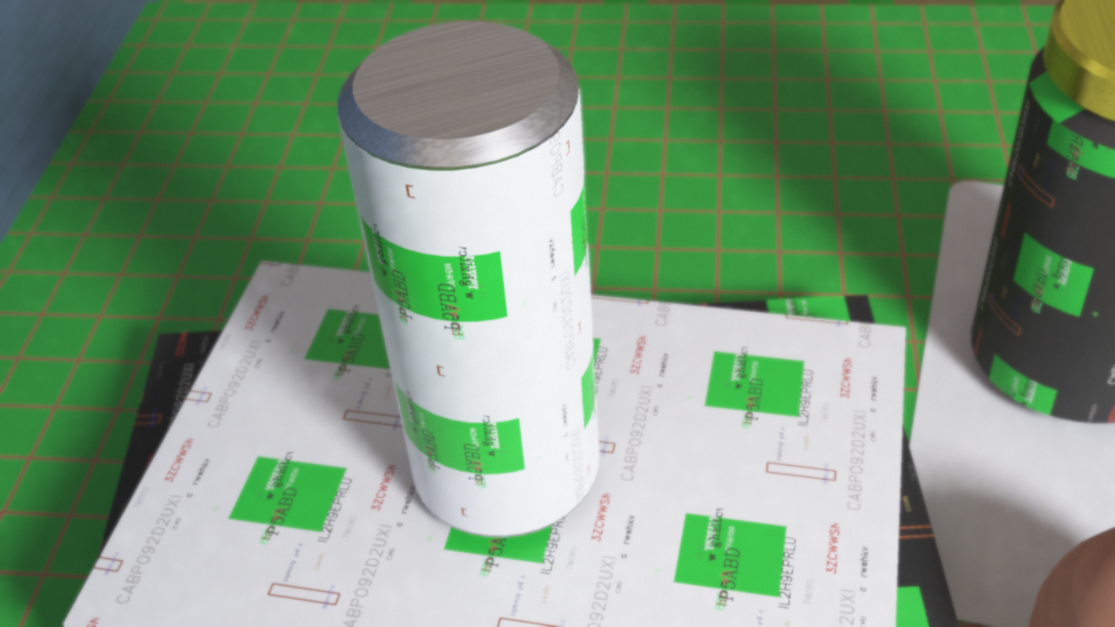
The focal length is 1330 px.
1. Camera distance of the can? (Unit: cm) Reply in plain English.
I'd say 29.2 cm.
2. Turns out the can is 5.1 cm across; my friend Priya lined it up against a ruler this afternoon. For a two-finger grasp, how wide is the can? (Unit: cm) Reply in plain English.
5.1 cm
